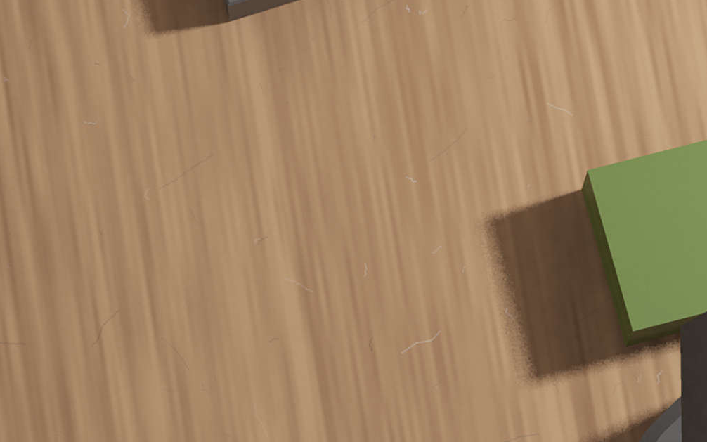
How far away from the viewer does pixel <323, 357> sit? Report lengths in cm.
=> I'd say 99.5 centimetres.
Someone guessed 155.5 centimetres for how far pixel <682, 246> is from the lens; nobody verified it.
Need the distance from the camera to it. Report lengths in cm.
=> That's 97.5 centimetres.
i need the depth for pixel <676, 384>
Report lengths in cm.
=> That's 99.3 centimetres.
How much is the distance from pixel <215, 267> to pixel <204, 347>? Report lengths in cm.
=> My estimate is 2.4 centimetres.
